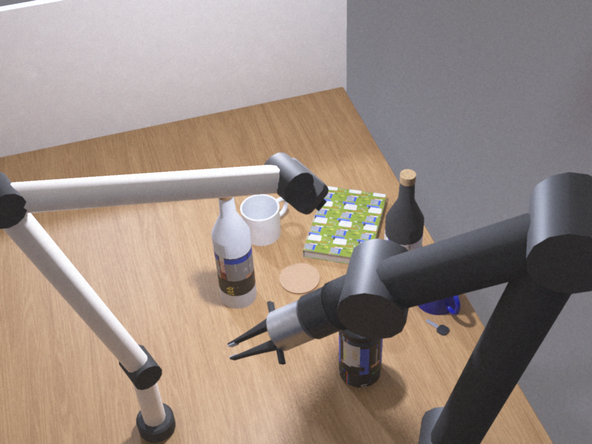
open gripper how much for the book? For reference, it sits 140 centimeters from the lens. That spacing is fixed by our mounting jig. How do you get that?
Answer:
Distance from the camera = 140.0 cm (your figure)
Endpoints: (314, 217), (377, 234)
Size in pixels = √((377 − 314)² + (234 − 217)²) = 65 px
Focal length ≈ 840 px
Actual size = distance from the camera × size in pixels / focal length = 140.0 × 65 / 840 = 10.8 cm
